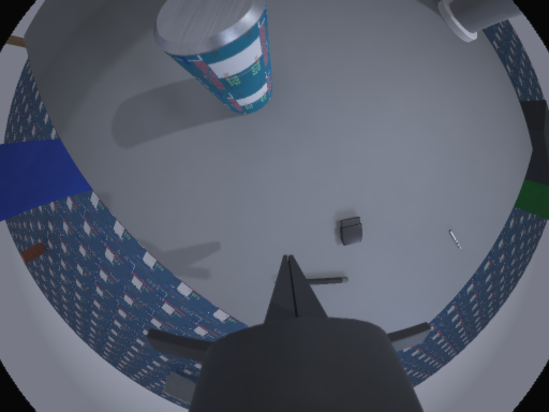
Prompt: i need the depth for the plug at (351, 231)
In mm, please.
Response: 203 millimeters

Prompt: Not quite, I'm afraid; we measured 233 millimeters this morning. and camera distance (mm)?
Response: 233 millimeters

